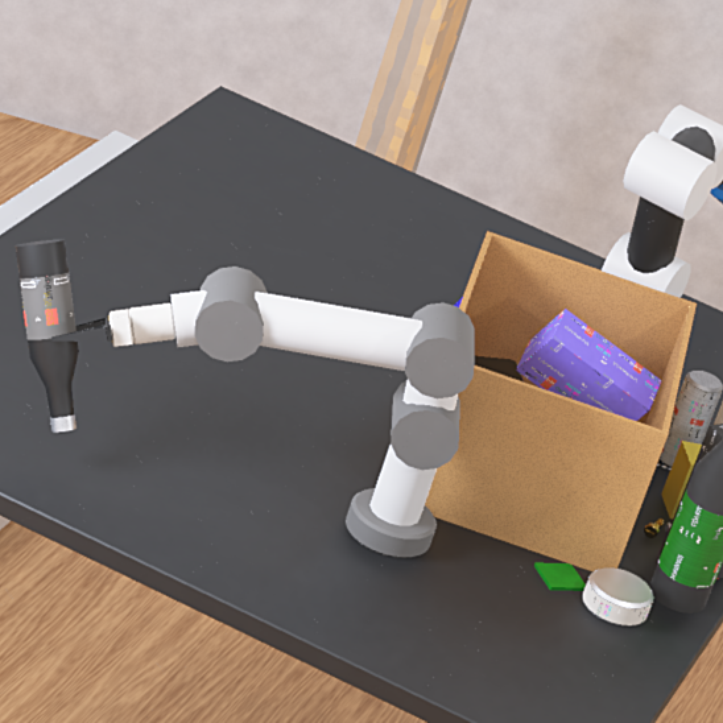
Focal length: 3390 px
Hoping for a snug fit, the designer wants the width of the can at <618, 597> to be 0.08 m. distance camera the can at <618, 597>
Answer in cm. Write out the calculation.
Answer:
Actual size ≈ 8.2 cm
Opposite edges: (586, 584), (647, 609)
Apparent size = √((647 − 586)² + (609 − 584)²) = 66 px
Depth = focal length × actual size ÷ apparent size = 3390 × 8.2 ÷ 66 = 421.2 cm
